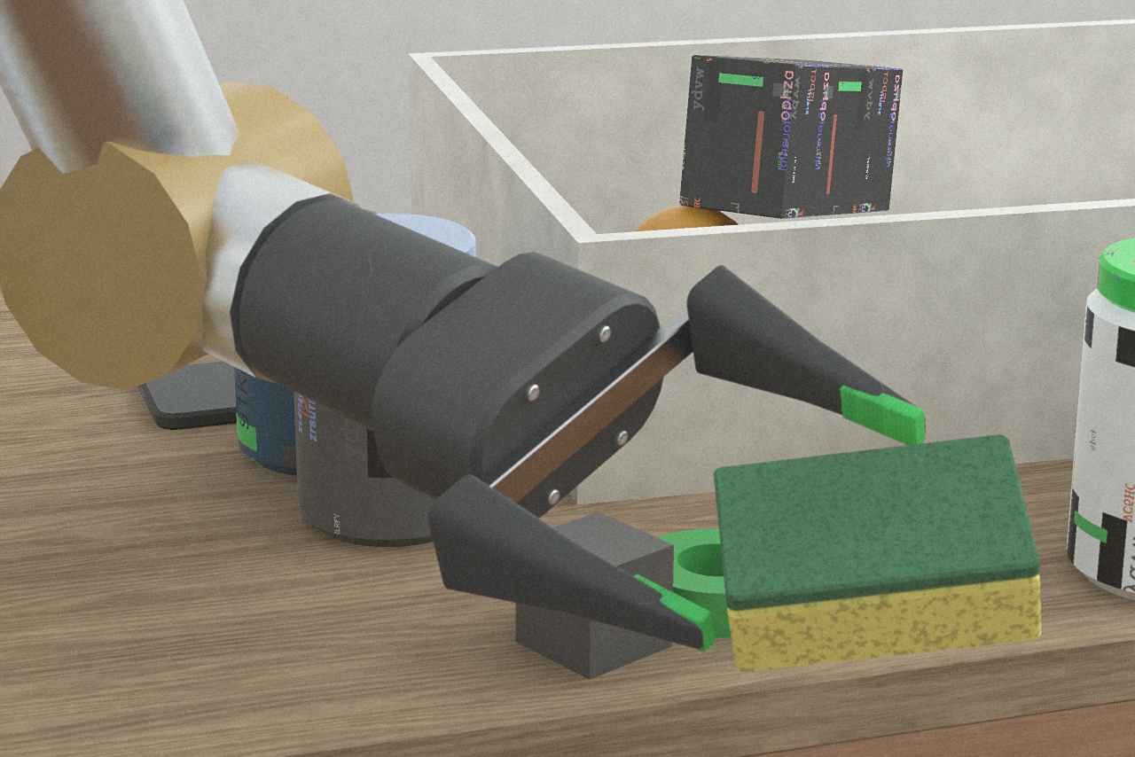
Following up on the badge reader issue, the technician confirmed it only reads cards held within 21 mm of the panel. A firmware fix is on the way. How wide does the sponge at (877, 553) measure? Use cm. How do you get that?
Distance ≈ 65.8 cm
Edge pixels: (722, 569), (1032, 535)
Size in pixels = √((1032 − 722)² + (569 − 535)²) = 312 px
Focal length ≈ 2350 px
Actual size = distance × size in pixels / focal length = 65.8 × 312 / 2350 = 8.7 cm
